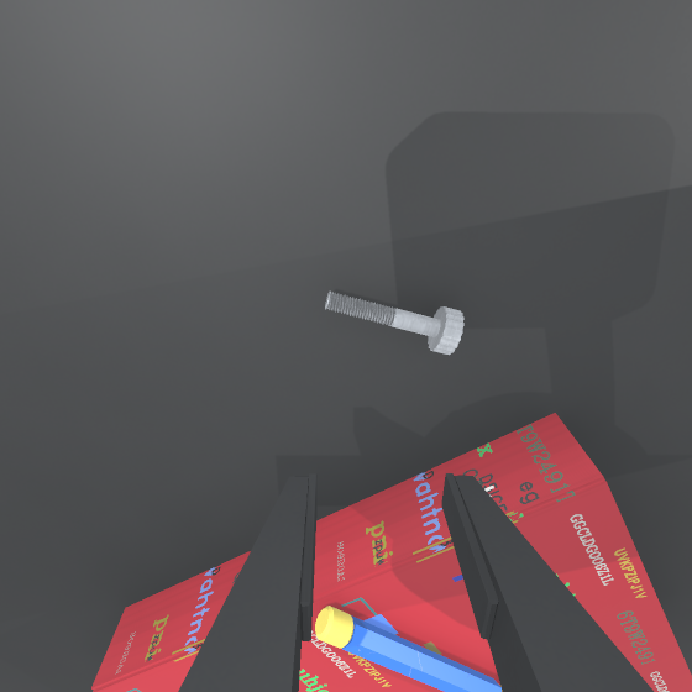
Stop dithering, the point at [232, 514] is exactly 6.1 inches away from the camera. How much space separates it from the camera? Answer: I'll go with the given 6.1 inches.
